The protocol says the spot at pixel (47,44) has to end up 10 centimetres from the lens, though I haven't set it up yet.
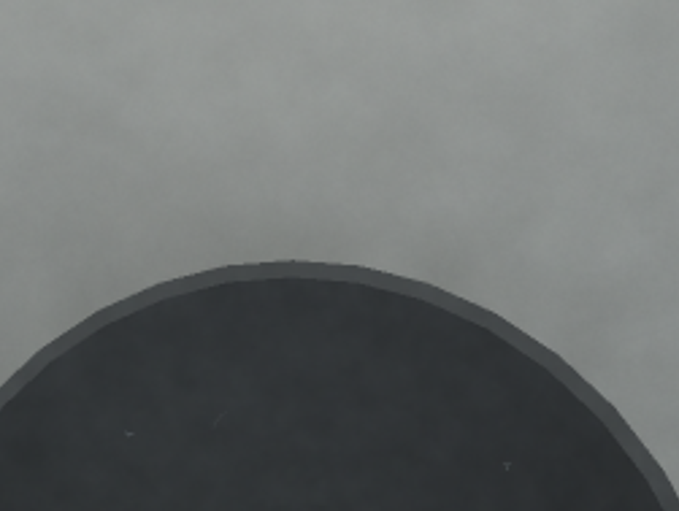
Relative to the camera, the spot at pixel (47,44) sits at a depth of 22 centimetres.
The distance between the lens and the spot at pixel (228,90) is 22 centimetres.
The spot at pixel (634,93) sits 21 centimetres from the camera.
